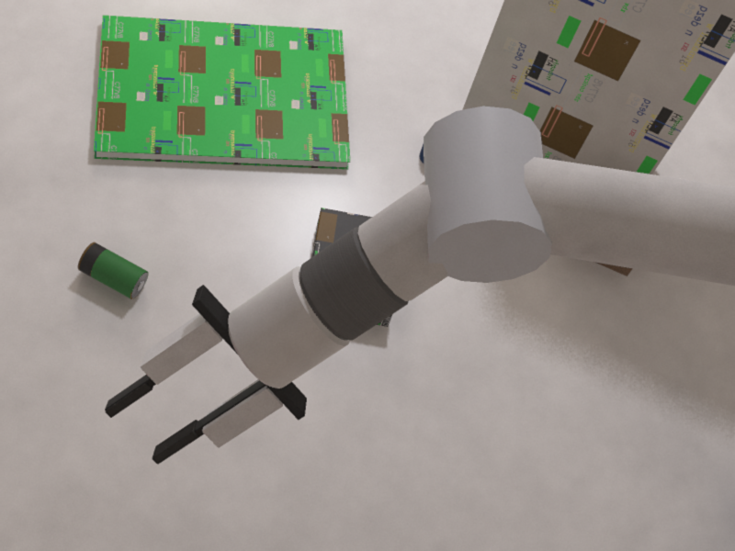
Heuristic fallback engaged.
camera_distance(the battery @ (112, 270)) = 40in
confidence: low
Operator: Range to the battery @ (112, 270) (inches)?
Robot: 35.6
